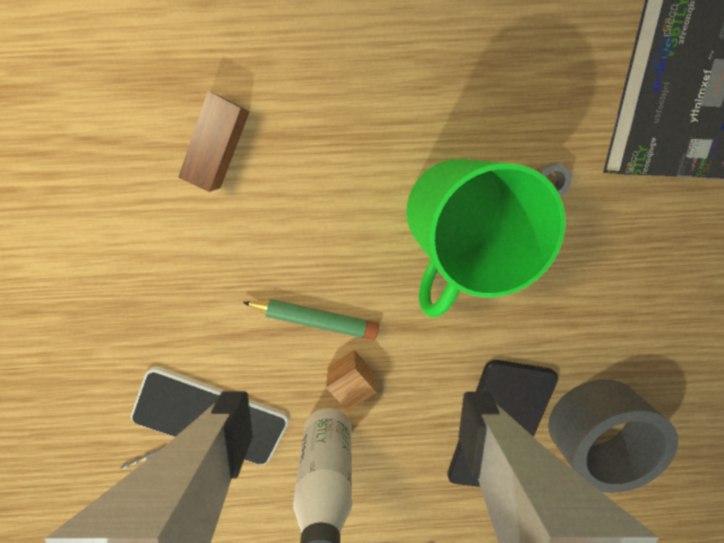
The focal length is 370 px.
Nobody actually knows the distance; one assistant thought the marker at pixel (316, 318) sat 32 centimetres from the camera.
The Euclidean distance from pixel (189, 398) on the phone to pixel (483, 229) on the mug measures 31.9 centimetres.
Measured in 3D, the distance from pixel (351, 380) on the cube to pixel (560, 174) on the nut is 24.9 centimetres.
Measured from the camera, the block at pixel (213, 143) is 26.5 centimetres away.
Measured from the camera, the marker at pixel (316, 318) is 32.5 centimetres away.
